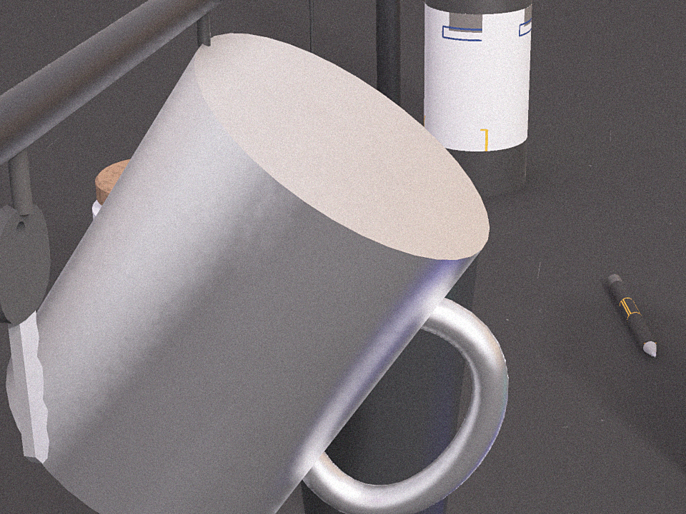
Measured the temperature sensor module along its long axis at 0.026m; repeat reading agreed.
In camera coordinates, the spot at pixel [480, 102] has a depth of 1.18m.
